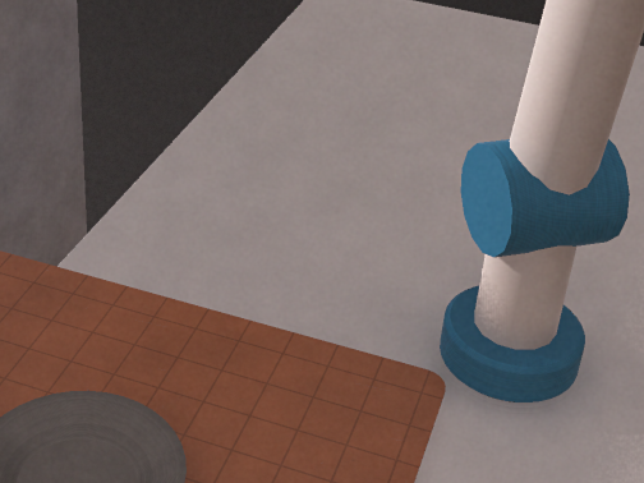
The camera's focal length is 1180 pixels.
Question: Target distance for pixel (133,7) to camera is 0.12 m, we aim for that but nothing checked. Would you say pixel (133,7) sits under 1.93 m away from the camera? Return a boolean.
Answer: False

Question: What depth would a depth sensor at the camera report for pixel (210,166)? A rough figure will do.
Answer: 1.11 m.

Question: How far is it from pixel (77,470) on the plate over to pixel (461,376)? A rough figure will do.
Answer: 0.29 m.

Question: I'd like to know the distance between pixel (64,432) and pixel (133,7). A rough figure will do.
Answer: 2.17 m.

